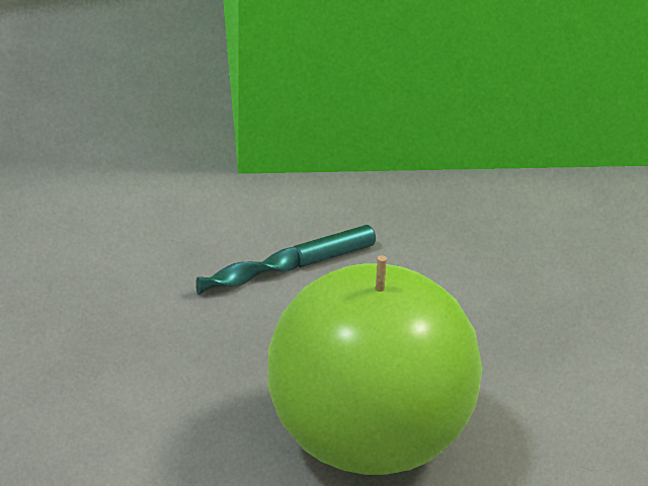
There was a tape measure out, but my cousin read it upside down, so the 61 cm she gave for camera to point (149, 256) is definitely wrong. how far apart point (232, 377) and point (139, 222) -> 9.2 cm
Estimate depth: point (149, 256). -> 48.8 cm
